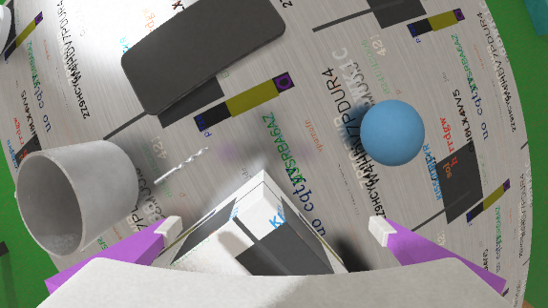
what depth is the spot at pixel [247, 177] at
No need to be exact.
23 centimeters.
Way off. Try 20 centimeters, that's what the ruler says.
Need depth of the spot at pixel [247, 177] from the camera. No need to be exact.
According to the information above, 20 centimeters.
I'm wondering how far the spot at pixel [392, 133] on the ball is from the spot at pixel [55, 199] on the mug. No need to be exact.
I get 27 centimeters.
